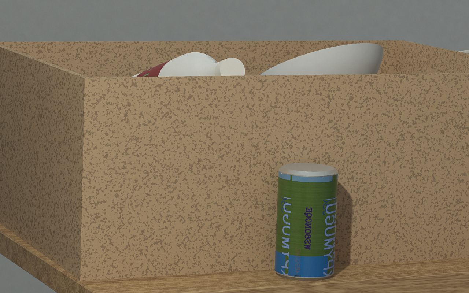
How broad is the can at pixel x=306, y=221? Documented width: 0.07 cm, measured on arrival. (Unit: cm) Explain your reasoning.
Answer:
0.07 cm can't be right, so I'll go by the picture.
Distance from the camera ~ 192.2 cm
Endpoints: (276, 220), (335, 223)
Apparent size = sqrt((335 - 276)**2 + (223 - 220)**2) = 59 px
Focal length ~ 1740 px
Physical size = distance from the camera * apparent size / focal length = 192.2 * 59 / 1740 = 6.5 cm
